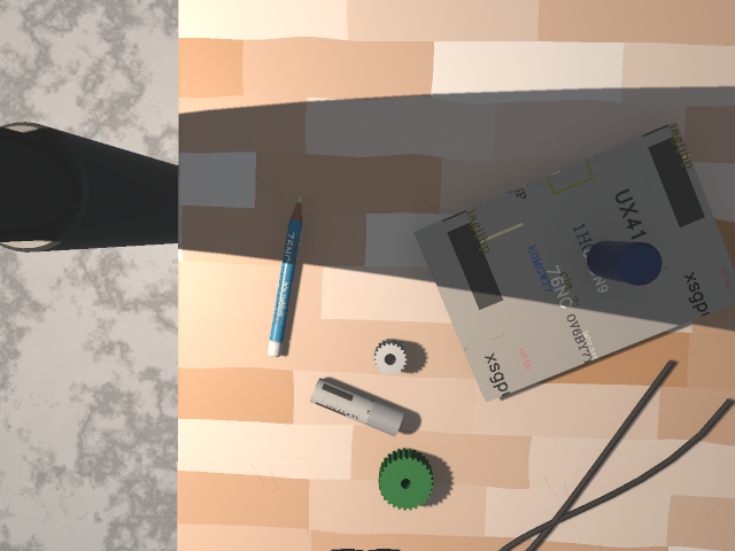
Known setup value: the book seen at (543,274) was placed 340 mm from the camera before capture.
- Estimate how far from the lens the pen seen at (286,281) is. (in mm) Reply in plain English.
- 351 mm from the camera.
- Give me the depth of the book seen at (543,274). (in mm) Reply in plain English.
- From what you told me, 340 mm.
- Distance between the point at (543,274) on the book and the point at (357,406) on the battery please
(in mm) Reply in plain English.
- Straight line: 130 mm.
